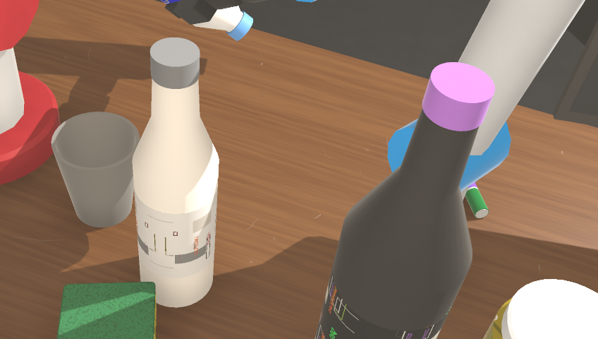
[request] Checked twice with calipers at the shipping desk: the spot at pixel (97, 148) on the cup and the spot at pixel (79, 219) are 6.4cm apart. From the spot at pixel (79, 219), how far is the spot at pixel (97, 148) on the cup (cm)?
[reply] 6.4
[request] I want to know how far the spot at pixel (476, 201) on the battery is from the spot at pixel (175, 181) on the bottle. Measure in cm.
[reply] 32.5
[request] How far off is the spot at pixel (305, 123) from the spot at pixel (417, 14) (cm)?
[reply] 153.9
